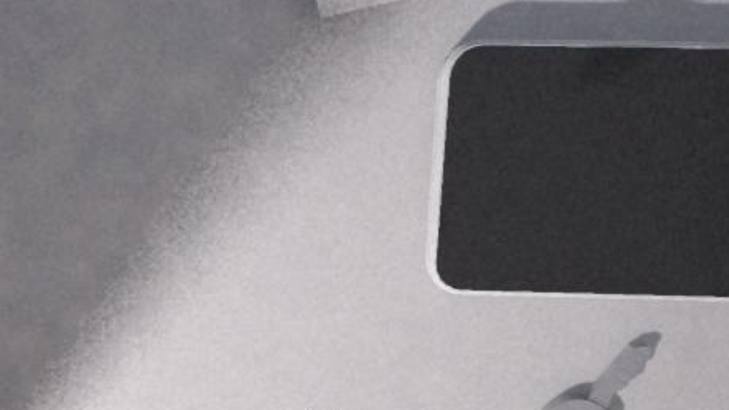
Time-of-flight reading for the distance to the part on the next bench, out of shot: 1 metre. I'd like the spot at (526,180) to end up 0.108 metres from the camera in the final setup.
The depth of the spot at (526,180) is 0.126 metres.
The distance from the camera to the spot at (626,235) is 0.13 metres.
